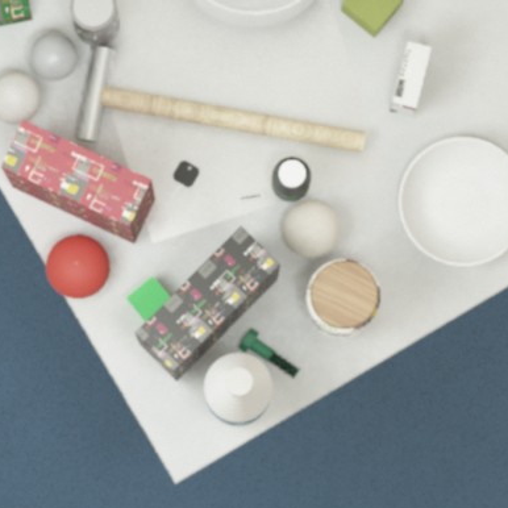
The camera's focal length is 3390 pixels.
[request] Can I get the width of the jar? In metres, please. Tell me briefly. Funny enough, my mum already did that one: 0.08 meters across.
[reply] 0.08 meters wide.
